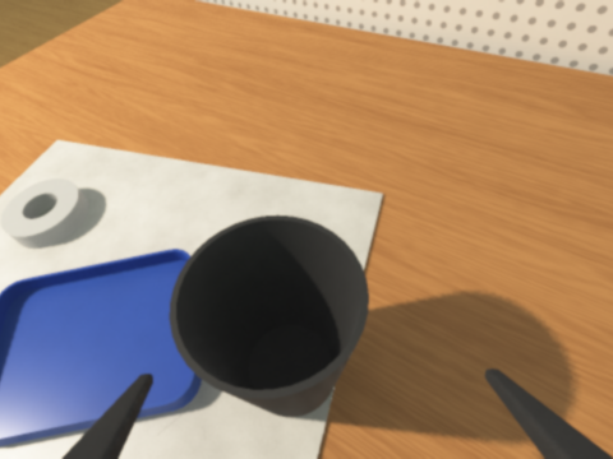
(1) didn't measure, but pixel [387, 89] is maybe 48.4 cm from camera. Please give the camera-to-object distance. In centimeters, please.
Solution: It's roughly 43 cm from the lens.
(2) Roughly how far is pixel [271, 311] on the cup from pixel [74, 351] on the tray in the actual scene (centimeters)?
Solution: Around 14.8 cm, point to point.
